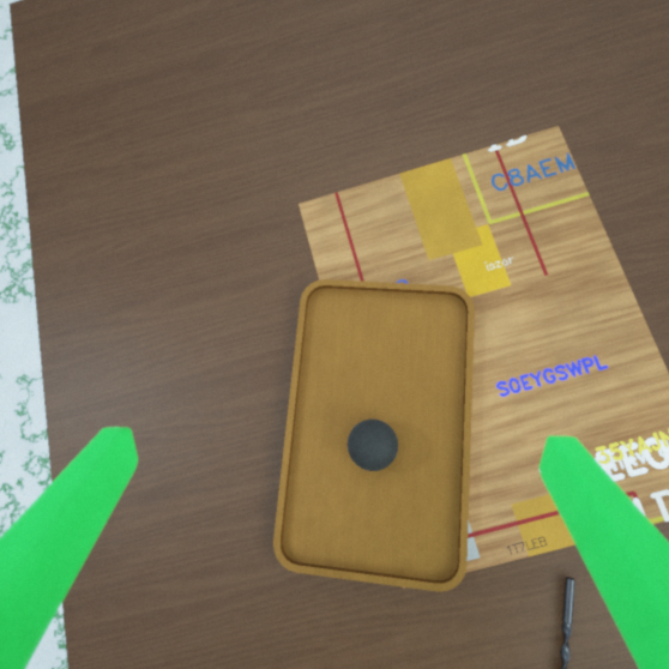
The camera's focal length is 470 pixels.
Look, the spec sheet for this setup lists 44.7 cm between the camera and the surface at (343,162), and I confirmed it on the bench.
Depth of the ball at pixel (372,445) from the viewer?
about 34.4 cm

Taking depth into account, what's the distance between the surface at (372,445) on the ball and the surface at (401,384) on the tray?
about 6.8 cm

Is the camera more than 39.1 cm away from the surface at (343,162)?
yes

